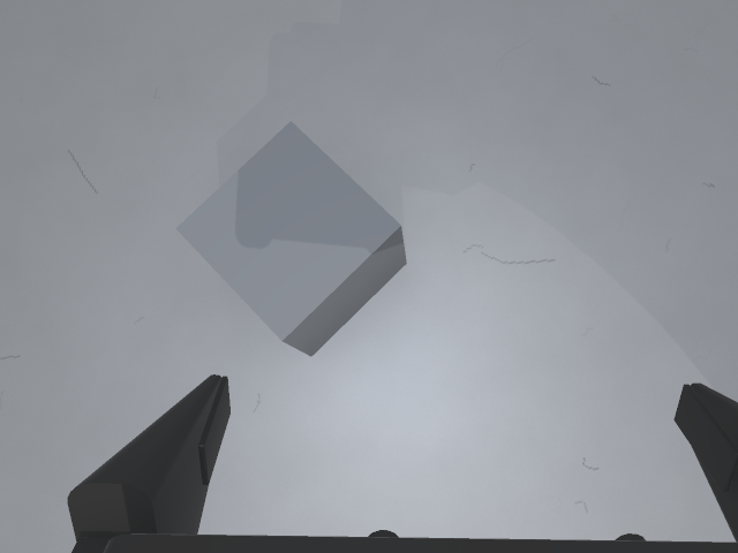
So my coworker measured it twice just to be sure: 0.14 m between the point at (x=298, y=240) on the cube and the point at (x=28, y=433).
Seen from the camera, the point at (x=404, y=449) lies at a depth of 0.24 m.
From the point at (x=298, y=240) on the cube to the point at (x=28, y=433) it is 0.14 m.
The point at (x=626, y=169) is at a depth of 0.255 m.
